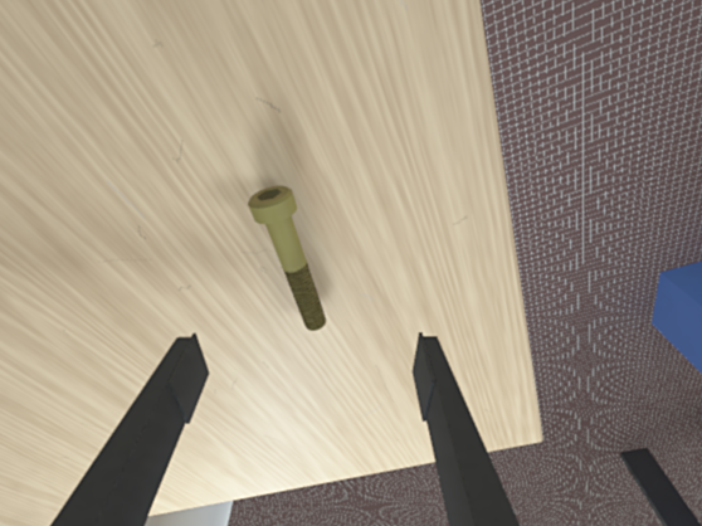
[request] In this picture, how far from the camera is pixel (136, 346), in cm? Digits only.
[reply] 16.8
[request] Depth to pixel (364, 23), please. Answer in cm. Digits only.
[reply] 9.3
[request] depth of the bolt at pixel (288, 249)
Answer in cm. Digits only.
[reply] 12.1
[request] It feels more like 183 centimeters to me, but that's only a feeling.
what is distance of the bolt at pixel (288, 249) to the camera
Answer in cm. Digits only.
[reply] 12.1
